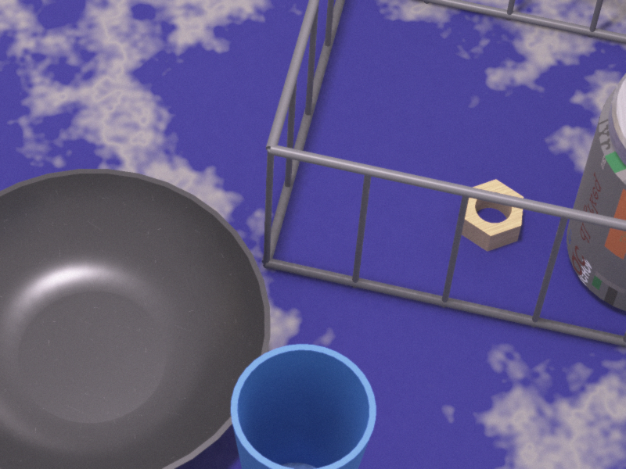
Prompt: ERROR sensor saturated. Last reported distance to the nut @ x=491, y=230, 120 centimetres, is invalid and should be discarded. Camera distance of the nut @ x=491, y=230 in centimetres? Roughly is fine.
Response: about 108 centimetres

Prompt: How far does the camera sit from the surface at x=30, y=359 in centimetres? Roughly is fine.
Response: about 104 centimetres

